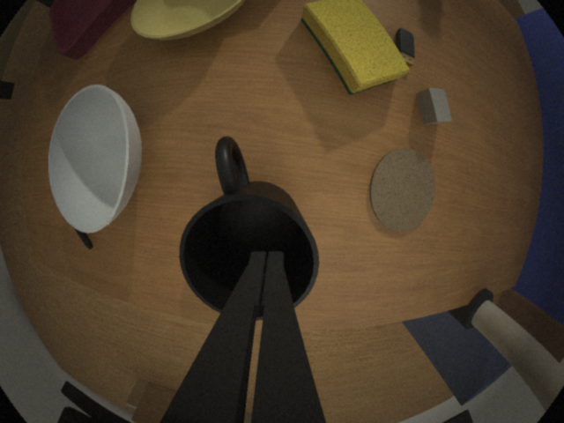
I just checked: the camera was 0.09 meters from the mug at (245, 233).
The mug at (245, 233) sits 0.09 meters from the camera.
